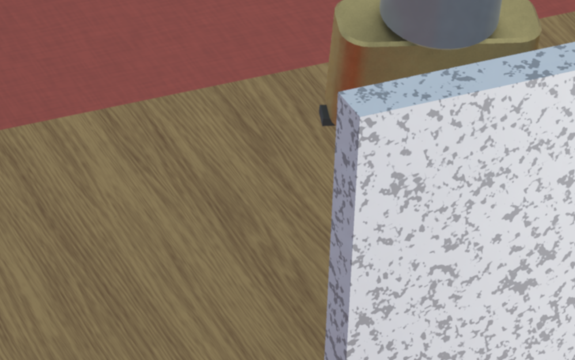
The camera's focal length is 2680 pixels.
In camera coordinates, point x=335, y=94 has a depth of 143cm.
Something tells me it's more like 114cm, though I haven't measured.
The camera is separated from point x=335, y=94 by 143cm.
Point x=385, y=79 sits 141cm from the camera.
